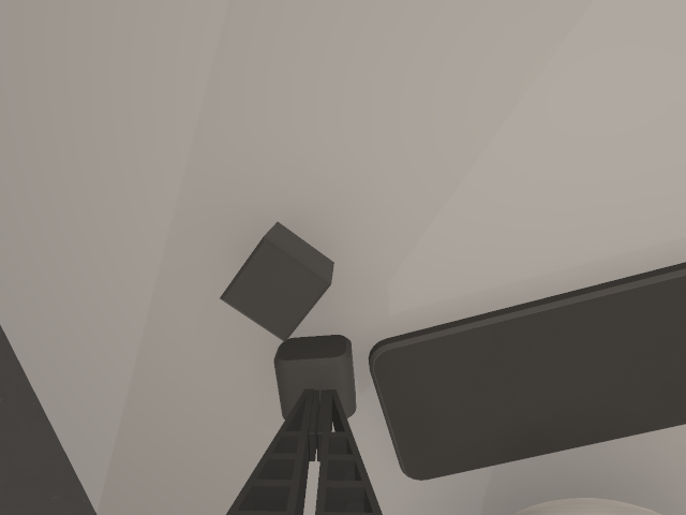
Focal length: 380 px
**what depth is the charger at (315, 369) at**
0.149m.

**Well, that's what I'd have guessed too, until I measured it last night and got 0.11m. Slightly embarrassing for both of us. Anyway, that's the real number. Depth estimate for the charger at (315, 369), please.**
0.11m.

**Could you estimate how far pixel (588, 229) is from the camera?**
0.114m.

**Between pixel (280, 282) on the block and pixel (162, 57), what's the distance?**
0.068m.

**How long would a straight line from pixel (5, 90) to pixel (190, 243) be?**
0.063m.

